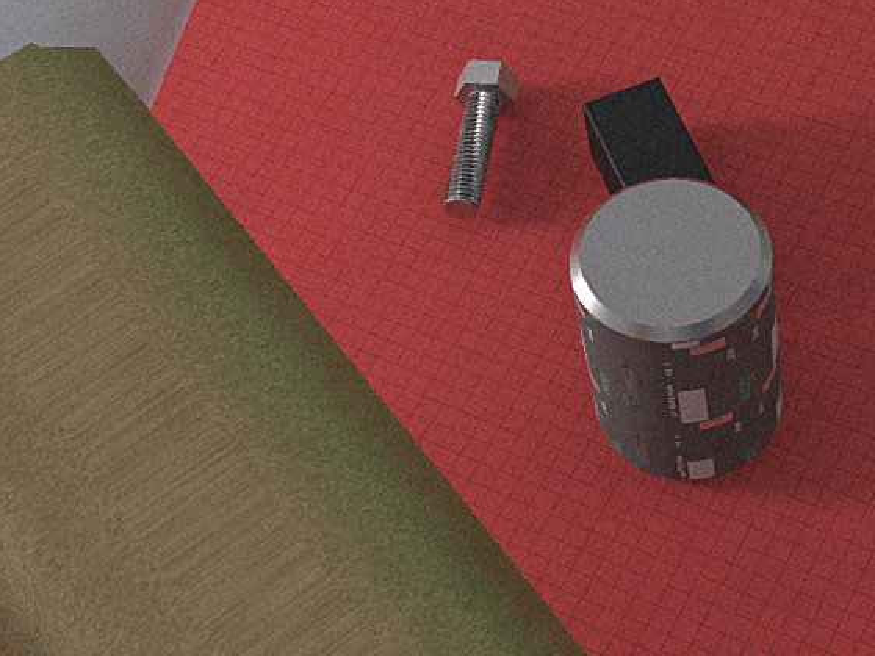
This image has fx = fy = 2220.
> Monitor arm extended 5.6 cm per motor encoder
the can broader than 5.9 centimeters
Yes
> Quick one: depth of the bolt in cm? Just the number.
98.6
